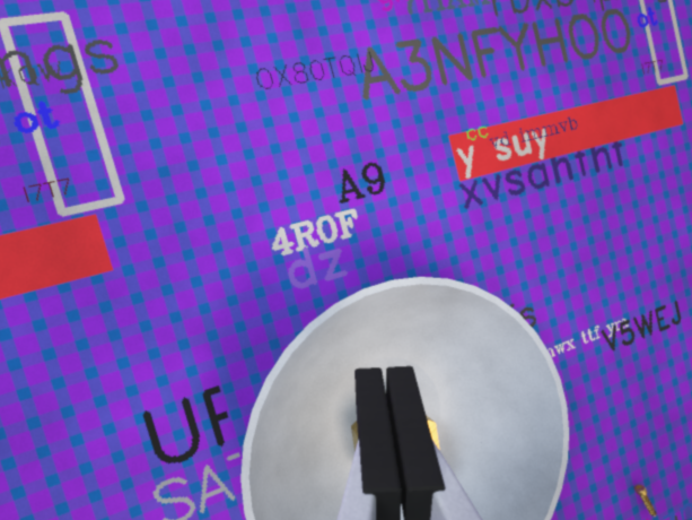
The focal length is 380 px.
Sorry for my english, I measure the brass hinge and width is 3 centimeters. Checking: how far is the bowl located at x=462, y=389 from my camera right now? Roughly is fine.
Depth: 21 centimeters.

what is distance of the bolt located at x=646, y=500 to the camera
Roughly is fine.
Maybe 25 centimeters.

